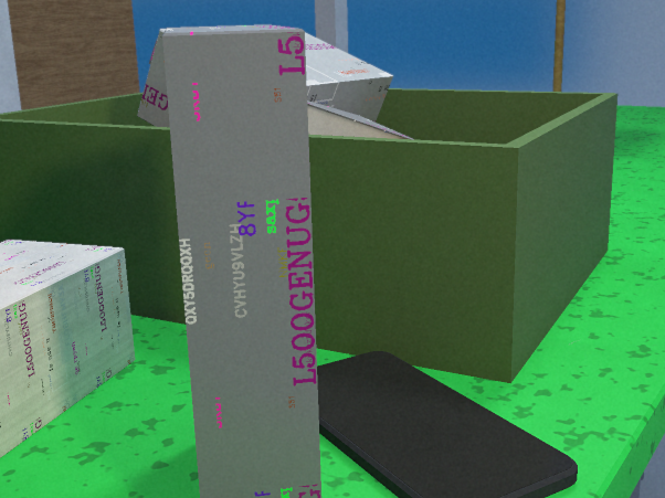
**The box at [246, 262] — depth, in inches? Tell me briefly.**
10.2 inches, roughly.

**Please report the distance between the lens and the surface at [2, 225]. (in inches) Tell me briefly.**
About 22.5 inches.

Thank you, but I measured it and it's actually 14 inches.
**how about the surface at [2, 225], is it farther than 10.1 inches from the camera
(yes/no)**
yes

